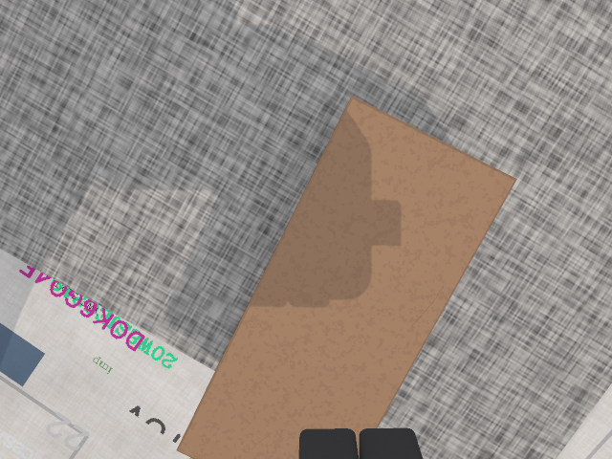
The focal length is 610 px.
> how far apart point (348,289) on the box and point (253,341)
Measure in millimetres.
39
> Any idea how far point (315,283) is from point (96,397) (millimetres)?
170
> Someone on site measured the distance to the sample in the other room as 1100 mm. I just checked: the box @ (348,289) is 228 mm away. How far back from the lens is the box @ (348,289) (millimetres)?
228
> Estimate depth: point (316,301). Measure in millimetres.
229
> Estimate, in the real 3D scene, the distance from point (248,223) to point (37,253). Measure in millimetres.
115
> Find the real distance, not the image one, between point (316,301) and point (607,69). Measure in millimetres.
189
